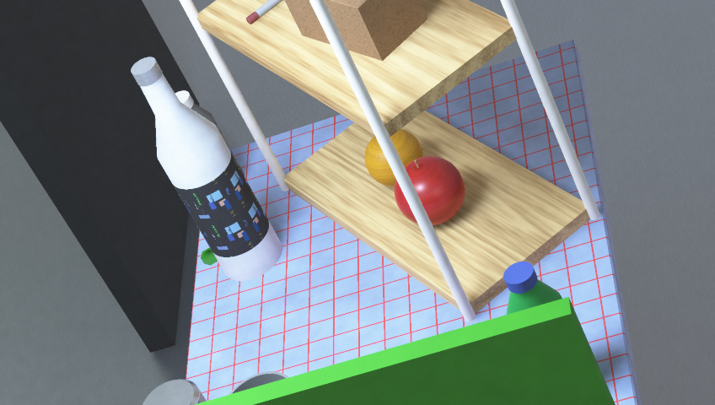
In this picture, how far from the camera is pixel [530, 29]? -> 3.71 m.
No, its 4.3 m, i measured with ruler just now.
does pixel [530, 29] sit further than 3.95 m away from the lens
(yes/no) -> Yes.
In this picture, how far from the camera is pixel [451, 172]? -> 2.35 m.
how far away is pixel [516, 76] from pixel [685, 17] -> 1.61 m.
